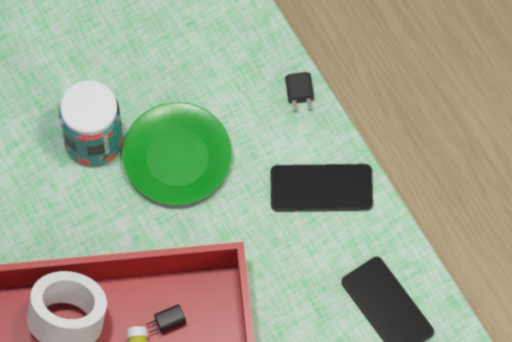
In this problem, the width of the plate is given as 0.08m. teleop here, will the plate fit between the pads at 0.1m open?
yep
